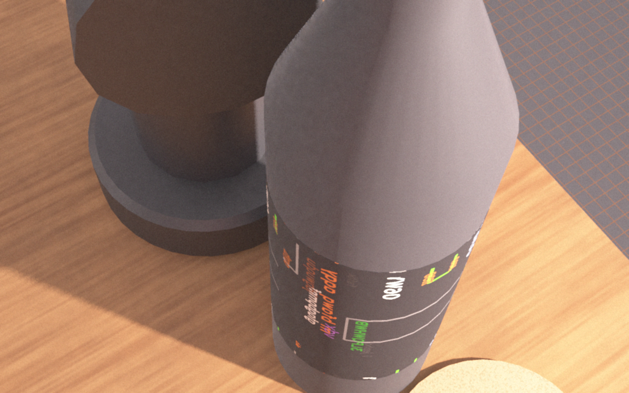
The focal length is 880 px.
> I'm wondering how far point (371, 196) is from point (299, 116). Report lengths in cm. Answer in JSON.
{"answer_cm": 2.9}
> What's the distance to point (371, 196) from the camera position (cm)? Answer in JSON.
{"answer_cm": 24}
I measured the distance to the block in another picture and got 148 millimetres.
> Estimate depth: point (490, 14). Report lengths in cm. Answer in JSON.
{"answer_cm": 169}
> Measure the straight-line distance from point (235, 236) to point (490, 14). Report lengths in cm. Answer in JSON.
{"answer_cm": 137.2}
